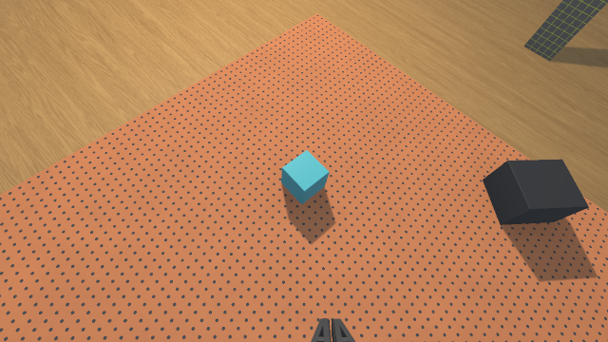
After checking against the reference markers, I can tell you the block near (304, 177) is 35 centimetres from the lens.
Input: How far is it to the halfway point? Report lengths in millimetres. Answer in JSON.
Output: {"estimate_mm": 175}
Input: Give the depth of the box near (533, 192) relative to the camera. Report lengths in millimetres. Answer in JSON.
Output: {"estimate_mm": 351}
